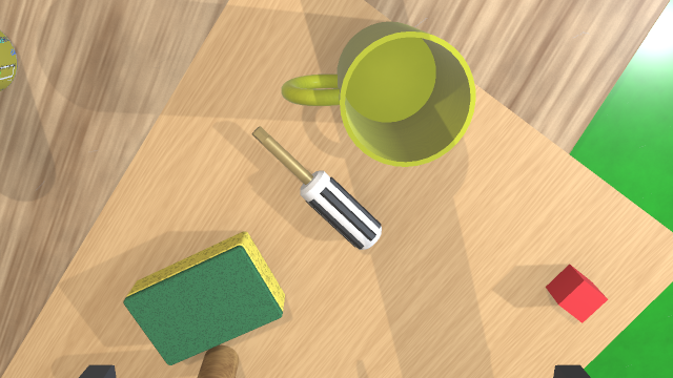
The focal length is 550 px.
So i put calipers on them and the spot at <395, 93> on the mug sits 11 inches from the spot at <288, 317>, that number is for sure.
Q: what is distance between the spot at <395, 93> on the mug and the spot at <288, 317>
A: 11 inches.
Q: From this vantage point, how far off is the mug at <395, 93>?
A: 21 inches.
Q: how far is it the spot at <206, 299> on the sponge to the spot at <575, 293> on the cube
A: 15.2 inches.
